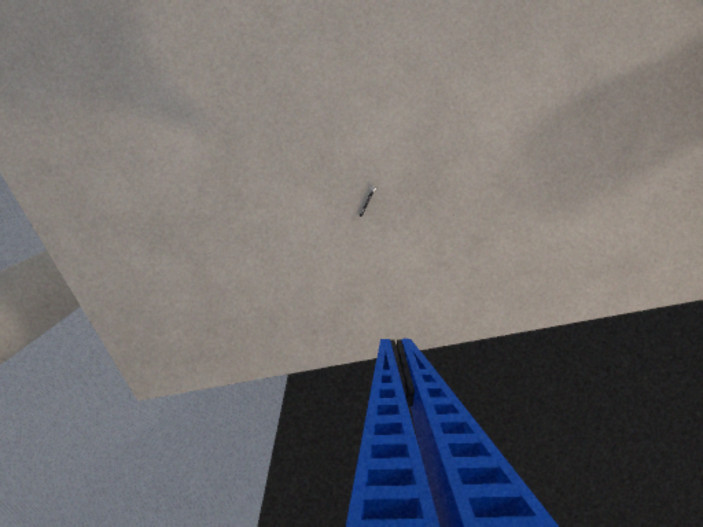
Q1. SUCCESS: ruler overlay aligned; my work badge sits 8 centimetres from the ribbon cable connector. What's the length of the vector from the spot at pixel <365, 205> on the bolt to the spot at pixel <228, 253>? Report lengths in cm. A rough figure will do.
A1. approximately 12 centimetres

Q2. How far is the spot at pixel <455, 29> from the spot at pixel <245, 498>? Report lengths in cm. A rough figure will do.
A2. approximately 200 centimetres

